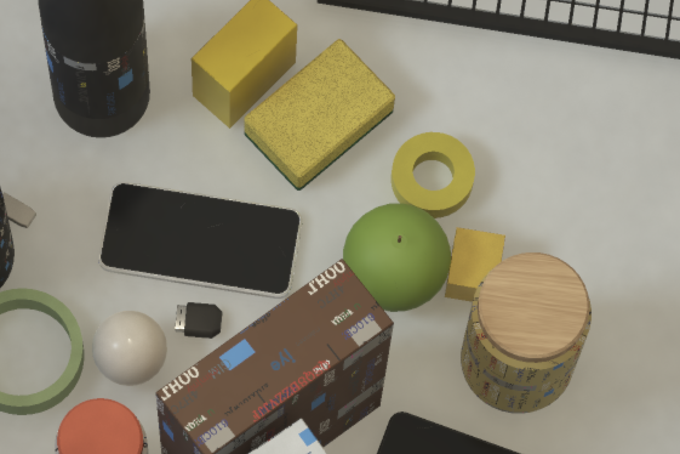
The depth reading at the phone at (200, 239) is 2.33 meters.
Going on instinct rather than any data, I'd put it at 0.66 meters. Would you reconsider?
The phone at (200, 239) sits 2.33 meters from the camera.
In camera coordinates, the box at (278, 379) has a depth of 2.09 meters.
